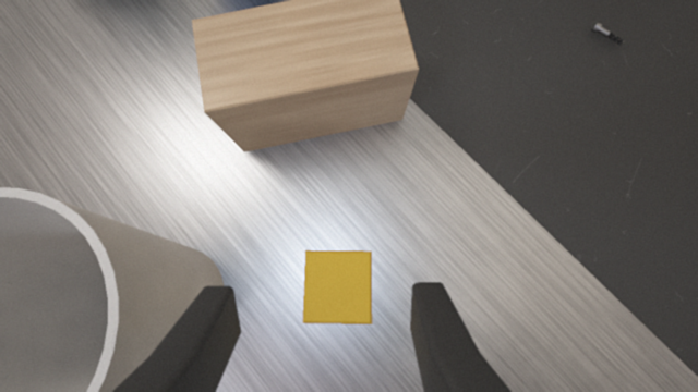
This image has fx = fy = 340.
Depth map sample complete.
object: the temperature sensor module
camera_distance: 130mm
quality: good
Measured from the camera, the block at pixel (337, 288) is 170mm away.
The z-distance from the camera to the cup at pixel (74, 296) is 172mm.
